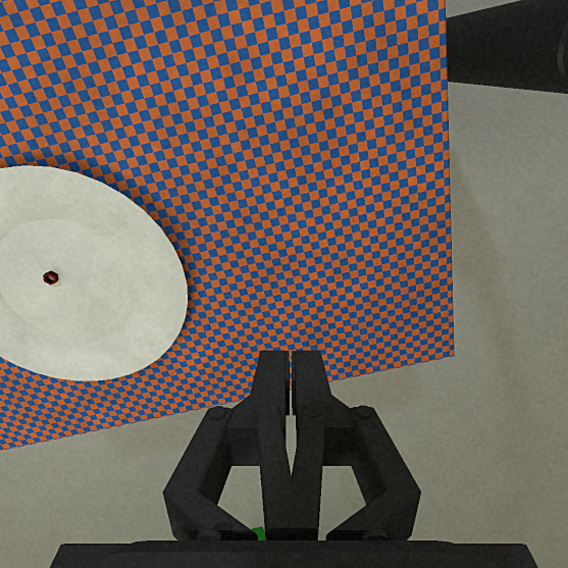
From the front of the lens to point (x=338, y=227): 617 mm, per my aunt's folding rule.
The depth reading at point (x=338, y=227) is 617 mm.
